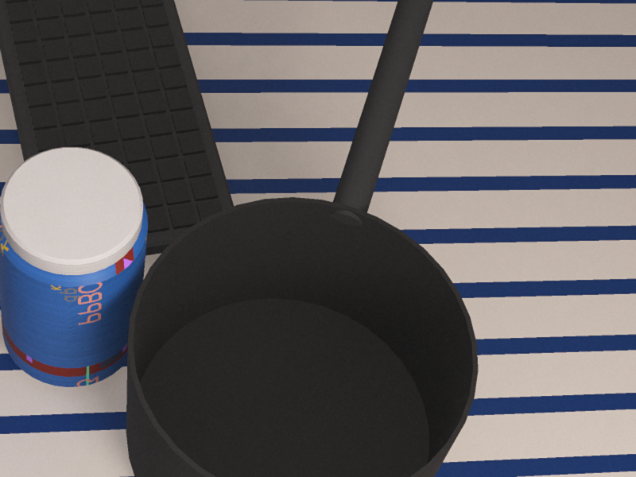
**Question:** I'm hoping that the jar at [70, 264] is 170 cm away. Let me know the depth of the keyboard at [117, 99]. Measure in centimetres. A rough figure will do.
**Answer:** 107 cm

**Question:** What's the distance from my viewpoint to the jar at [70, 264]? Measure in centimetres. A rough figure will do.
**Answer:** 84 cm

